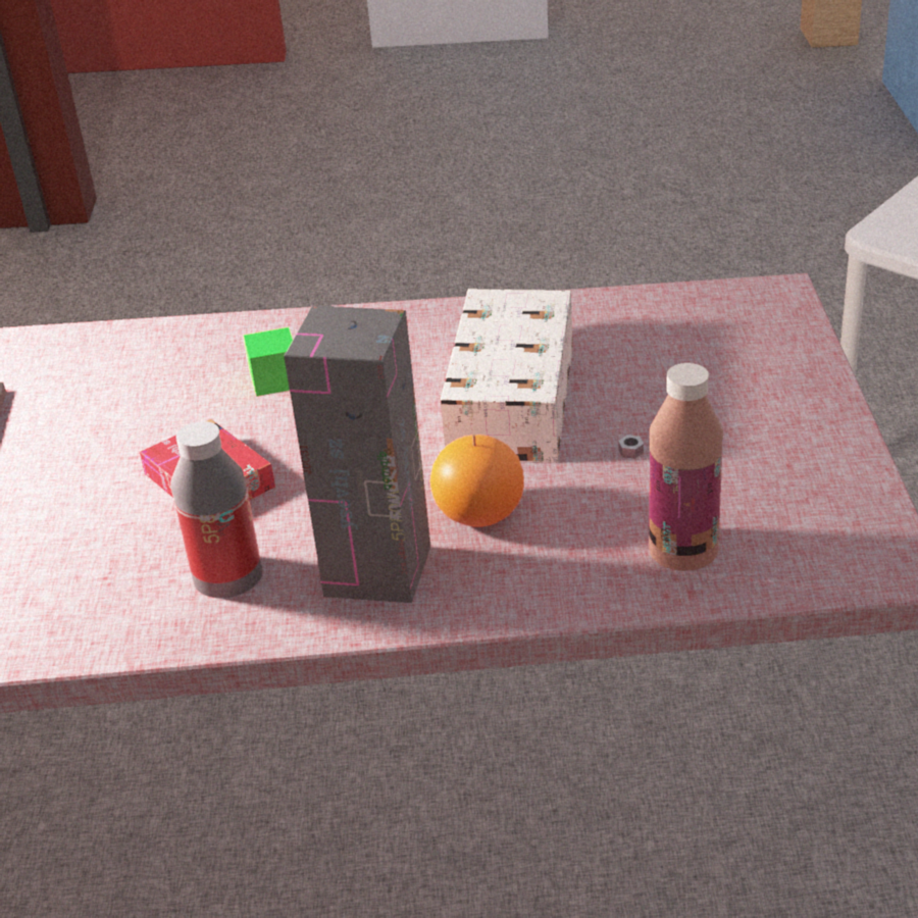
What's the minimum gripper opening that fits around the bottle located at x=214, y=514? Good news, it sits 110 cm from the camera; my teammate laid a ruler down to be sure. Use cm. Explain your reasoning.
Distance from the camera ≈ 110.0 cm (given)
Edge pixels: (177, 517), (249, 501)
Size in the image = √((249 − 177)² + (517 − 501)²) = 74 px
Focal length ≈ 1500 px
Real size = distance from the camera × size in the image / focal length = 110.0 × 74 / 1500 = 5.4 cm
